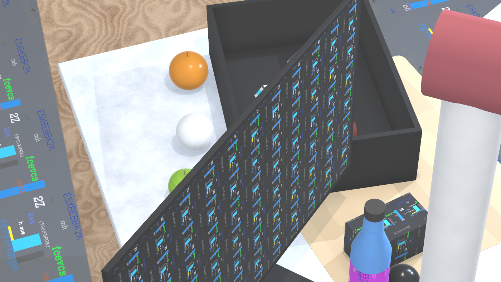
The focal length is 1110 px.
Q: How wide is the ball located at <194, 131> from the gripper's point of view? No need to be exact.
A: 7 cm
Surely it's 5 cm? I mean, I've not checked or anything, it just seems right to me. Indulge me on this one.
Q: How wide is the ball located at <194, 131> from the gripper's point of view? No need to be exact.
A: 7 cm
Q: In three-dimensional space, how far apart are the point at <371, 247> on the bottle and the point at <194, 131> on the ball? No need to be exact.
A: 46 cm
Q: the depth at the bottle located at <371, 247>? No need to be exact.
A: 160 cm
